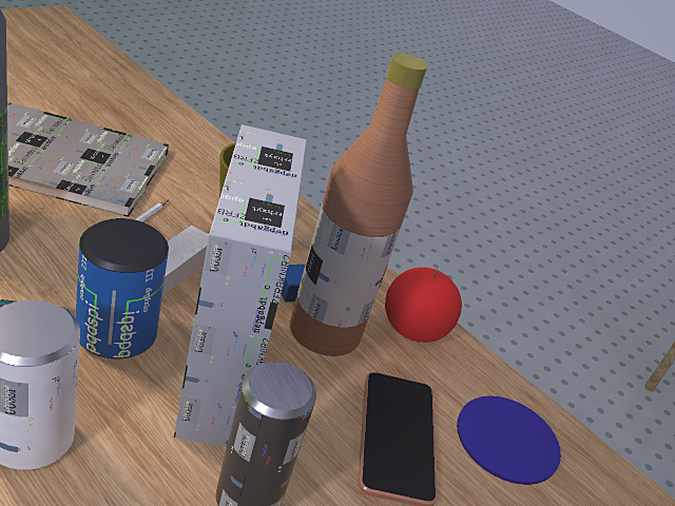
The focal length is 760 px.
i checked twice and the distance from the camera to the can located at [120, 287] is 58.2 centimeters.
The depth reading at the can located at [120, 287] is 58.2 centimeters.
